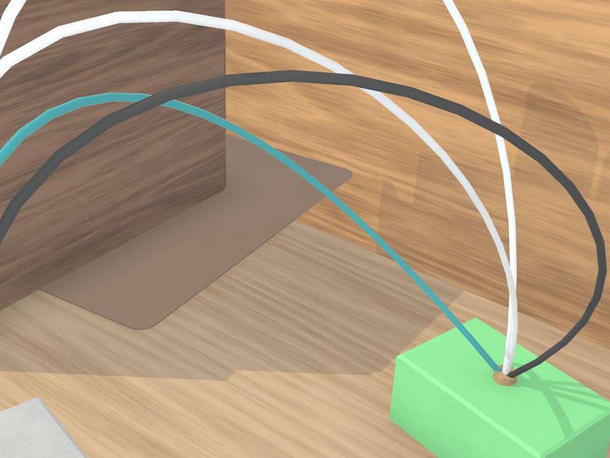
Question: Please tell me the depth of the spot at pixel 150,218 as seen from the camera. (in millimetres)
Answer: The camera is 801 mm from the spot at pixel 150,218.

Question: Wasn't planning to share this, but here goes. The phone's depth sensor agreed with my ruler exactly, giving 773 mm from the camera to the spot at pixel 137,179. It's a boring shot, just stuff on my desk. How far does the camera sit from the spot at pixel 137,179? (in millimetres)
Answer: According to the information above, 773 mm.

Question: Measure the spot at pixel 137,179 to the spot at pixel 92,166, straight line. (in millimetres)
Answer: It comes to 58 mm.

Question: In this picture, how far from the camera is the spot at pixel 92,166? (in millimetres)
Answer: The depth is 722 mm.

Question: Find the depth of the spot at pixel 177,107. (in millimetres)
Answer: Depth: 412 mm.

